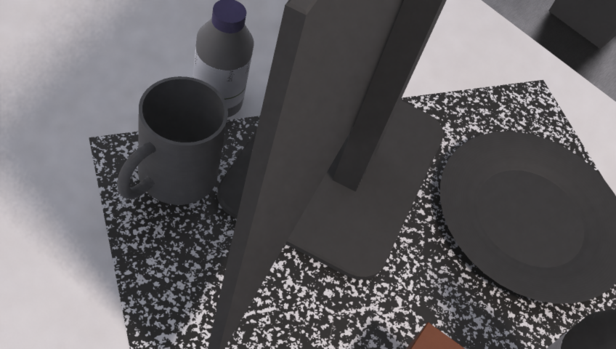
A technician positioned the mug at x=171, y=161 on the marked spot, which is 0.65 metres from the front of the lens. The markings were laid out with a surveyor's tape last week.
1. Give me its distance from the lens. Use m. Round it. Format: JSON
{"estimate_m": 0.65}
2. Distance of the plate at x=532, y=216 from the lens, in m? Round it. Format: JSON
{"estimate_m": 0.78}
